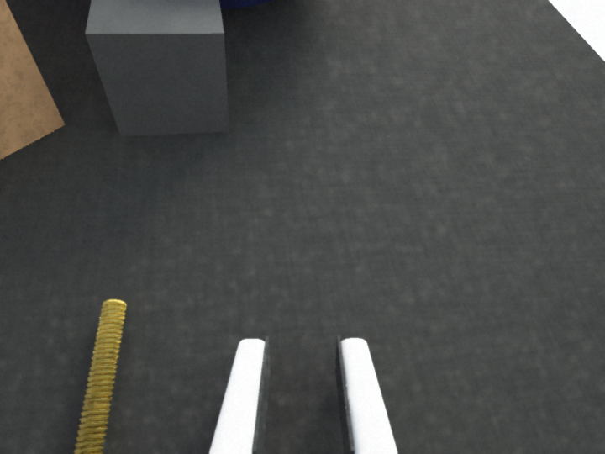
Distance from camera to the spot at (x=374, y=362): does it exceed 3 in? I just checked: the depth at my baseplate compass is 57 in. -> Yes.
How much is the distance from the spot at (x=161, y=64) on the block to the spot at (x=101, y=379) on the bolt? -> That's roughly 4 in.
